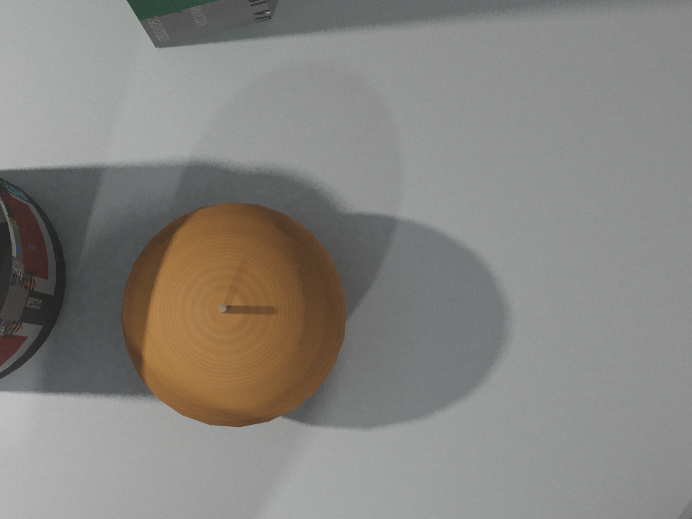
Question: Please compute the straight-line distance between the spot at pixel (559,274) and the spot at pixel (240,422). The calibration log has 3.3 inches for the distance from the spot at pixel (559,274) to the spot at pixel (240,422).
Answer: 3.3 inches

